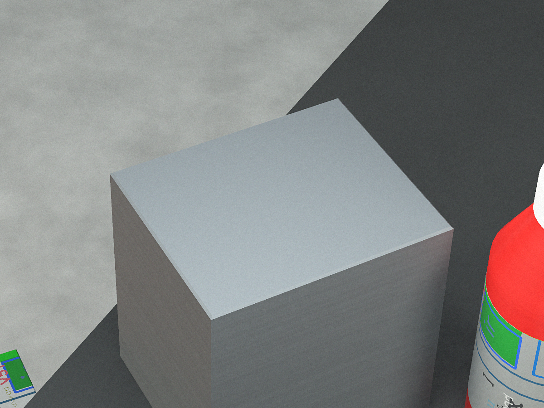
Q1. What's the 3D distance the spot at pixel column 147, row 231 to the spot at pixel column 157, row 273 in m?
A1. roughly 0.015 m

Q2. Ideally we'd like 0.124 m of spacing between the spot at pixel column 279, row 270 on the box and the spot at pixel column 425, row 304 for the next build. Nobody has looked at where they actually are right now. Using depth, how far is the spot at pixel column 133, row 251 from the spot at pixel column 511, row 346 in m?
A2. roughly 0.129 m

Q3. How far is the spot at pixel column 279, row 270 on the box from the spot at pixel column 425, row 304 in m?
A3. roughly 0.062 m

